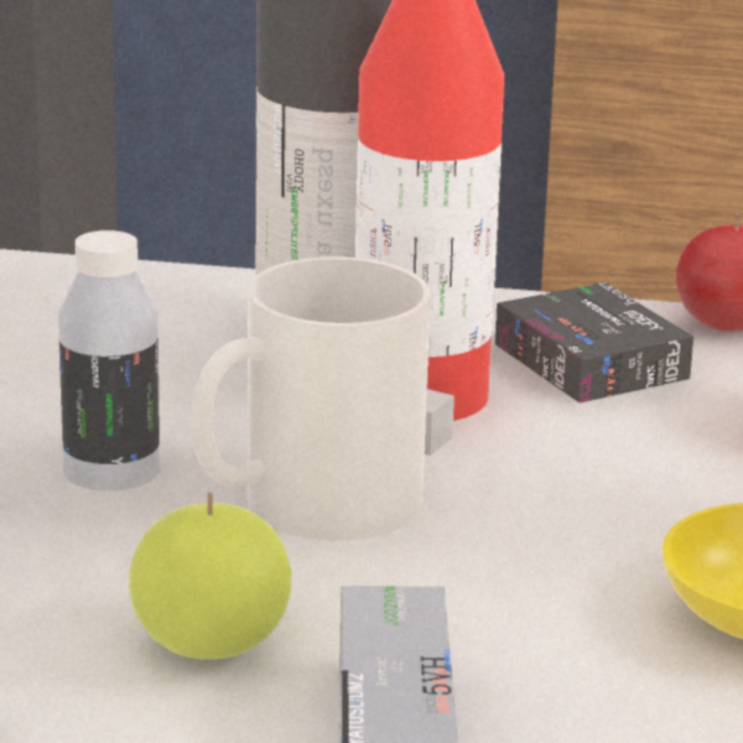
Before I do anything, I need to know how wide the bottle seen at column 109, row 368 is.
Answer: ~4.8 centimeters
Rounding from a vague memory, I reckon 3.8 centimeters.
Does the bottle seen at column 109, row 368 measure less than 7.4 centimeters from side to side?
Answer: yes
